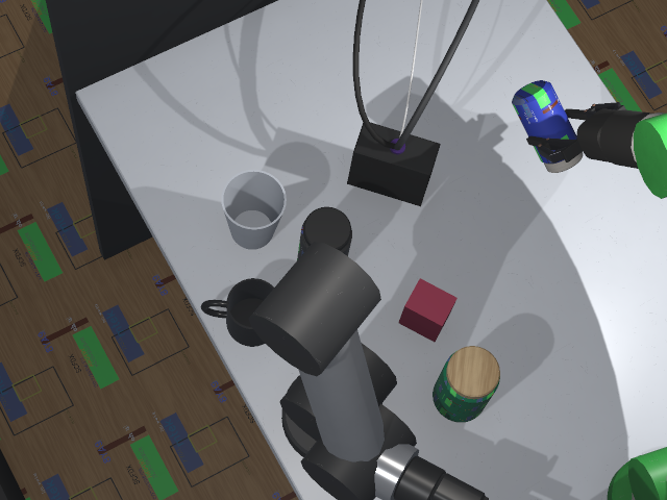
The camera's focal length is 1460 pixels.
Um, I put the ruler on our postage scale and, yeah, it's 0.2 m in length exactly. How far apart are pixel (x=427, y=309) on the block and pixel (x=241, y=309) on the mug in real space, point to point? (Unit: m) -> 0.27 m
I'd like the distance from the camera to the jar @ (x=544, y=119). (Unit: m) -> 2.01 m
